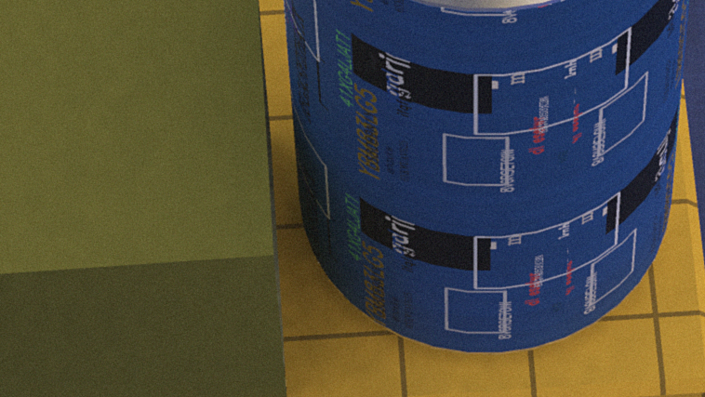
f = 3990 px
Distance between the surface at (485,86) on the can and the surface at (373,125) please 1.1 in
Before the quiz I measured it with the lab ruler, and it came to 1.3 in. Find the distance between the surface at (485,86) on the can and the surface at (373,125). 1.3 in
